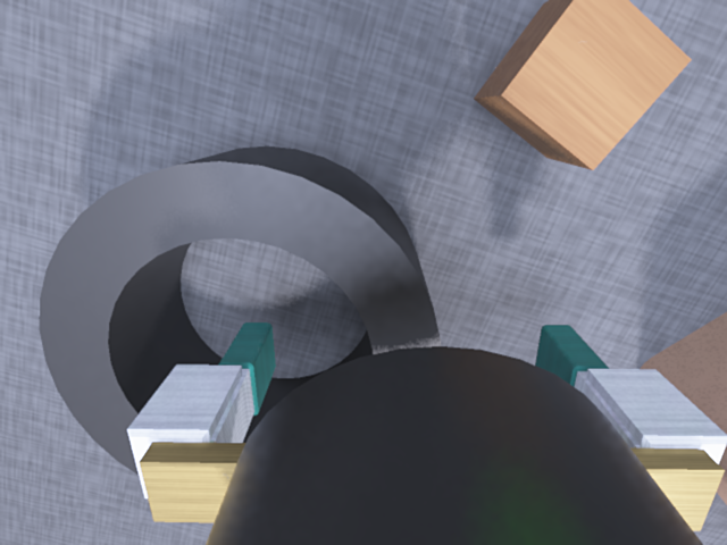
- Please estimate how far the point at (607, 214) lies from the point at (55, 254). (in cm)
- 17 centimeters
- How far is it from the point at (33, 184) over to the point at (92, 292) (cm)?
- 7 centimeters
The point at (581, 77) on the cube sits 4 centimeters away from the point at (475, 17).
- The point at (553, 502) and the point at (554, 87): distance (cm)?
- 9 centimeters
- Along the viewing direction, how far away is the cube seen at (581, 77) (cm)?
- 10 centimeters
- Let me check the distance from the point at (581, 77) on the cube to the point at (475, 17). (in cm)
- 4 centimeters
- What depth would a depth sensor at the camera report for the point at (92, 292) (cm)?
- 10 centimeters
